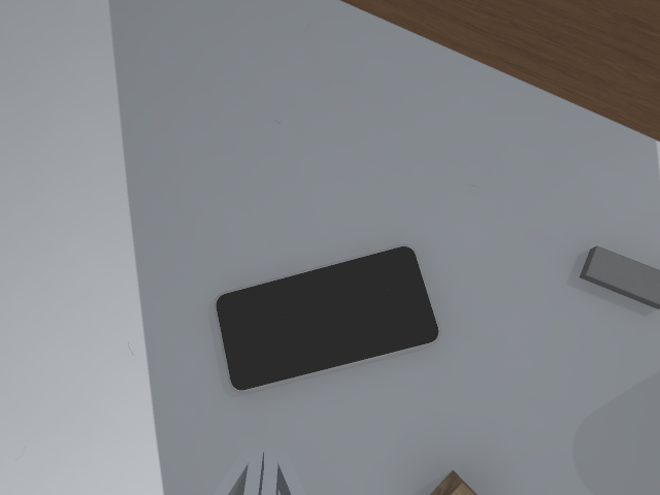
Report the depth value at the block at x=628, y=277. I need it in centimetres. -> Around 30.7 cm.
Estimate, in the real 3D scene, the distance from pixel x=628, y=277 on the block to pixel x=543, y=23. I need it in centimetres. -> Somewhere around 132.4 cm.
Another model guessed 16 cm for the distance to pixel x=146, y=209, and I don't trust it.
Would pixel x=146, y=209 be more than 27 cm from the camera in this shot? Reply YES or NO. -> YES
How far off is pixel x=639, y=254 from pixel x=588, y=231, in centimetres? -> Roughly 3.4 cm.
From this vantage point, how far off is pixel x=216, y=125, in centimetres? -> It's roughly 36.7 cm from the lens.
